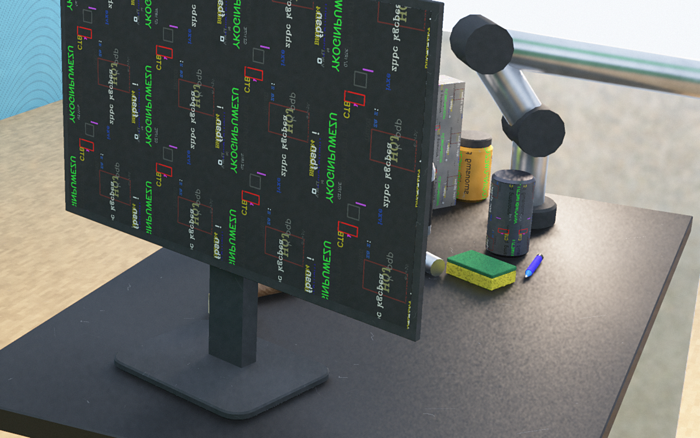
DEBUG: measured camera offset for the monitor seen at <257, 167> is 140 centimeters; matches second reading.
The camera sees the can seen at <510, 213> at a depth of 190 centimeters.
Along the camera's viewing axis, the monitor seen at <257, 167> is 140 centimeters out.
